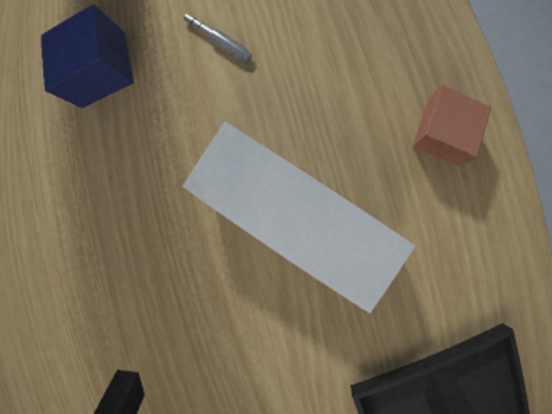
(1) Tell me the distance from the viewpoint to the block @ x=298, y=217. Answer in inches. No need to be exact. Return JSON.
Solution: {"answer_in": 7}
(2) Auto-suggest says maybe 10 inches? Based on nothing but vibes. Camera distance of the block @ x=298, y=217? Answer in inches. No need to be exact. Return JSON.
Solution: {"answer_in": 7}
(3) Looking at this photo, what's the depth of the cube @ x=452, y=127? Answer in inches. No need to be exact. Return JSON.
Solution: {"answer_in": 8}
